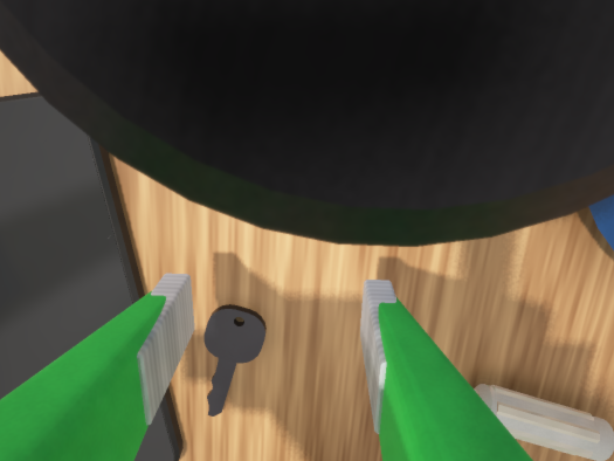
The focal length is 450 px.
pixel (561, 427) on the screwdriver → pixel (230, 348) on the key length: 12.5 cm
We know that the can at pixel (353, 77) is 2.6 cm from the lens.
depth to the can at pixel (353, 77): 2.6 cm
